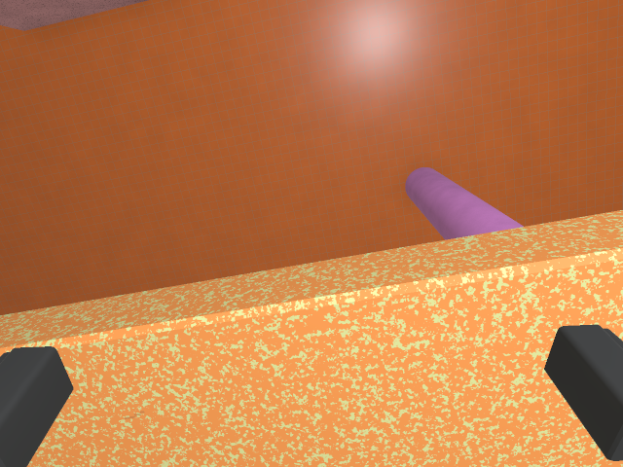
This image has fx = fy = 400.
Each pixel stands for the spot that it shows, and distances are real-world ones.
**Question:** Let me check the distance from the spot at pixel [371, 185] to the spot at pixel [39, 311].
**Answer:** 89.8 cm

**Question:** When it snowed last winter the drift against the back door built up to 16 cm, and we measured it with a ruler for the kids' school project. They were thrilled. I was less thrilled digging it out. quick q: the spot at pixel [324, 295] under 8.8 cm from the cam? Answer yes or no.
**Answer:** no

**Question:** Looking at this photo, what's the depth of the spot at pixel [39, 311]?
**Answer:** 14.1 cm

